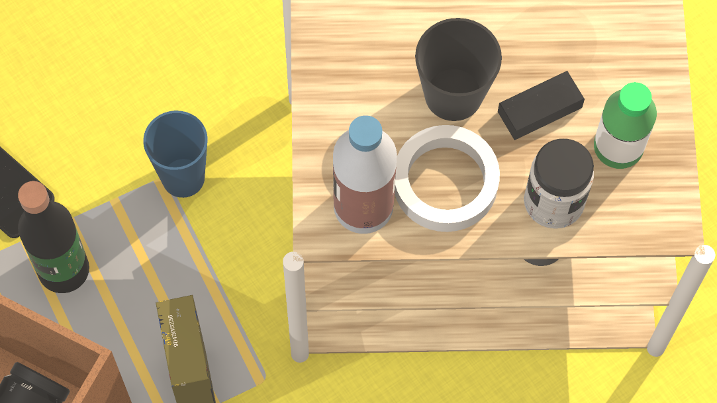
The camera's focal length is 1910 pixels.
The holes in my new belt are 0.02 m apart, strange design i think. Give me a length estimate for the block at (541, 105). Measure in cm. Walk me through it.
Distance from the camera ≈ 189.5 cm
Edges: (504, 122), (577, 87)
Span in the image = √((577 − 504)² + (122 − 87)²) = 81 px
Real span = distance from the camera × span in the image / focal length = 189.5 × 81 / 1910 = 8.0 cm
